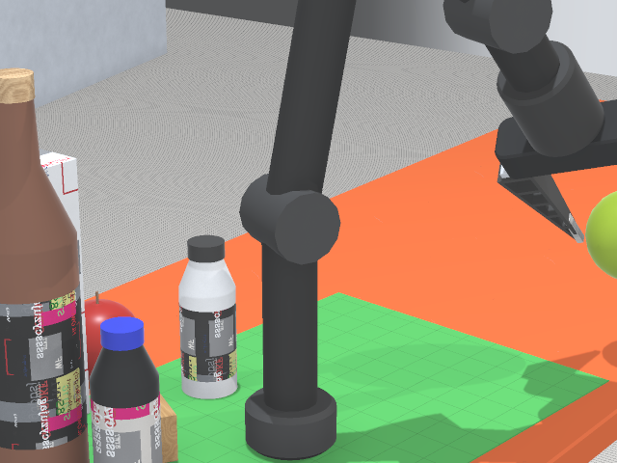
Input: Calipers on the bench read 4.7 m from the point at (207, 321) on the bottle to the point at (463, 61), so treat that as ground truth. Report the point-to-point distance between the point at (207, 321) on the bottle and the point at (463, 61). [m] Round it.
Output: It comes to 4.7 m.
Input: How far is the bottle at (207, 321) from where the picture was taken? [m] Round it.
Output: That's 1.15 m.
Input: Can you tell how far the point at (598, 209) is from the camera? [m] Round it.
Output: The camera is 1.2 m from the point at (598, 209).
